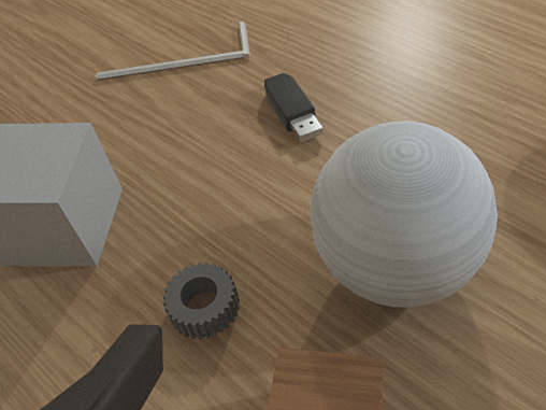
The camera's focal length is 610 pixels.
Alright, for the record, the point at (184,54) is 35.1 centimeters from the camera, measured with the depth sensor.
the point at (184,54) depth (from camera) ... 35.1 centimeters
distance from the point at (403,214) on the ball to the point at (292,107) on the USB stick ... 12.5 centimeters
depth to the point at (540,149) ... 27.5 centimeters
